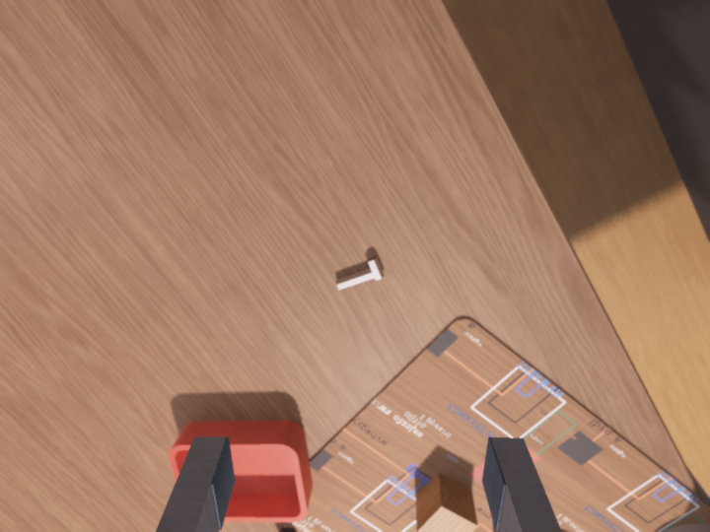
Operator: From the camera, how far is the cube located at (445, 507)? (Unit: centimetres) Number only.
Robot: 40.9
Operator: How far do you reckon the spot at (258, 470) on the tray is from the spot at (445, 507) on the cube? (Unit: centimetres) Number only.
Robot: 17.3
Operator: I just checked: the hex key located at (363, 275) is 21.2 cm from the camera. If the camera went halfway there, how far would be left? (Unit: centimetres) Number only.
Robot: 10.6
